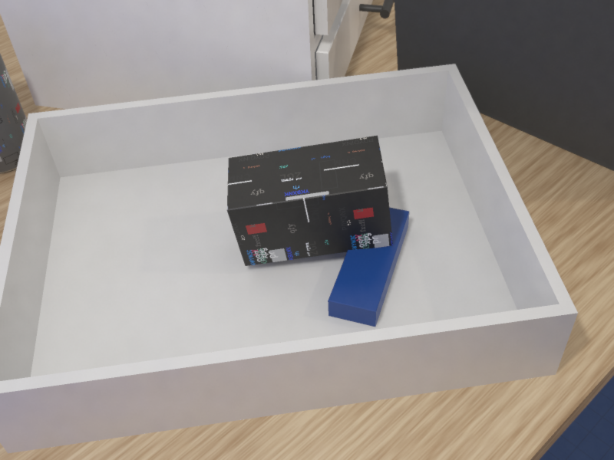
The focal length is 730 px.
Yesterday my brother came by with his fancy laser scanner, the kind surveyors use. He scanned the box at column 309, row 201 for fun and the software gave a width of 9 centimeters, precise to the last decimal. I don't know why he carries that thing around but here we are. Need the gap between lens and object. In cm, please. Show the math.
Physical size = 9.0 cm (given)
Opposite edges: (228, 212), (387, 190)
Size in the image = √((387 − 228)² + (212 − 190)²) = 161 px
Depth = focal length × physical size ÷ size in the image = 730 × 9.0 ÷ 161 = 40.8 cm
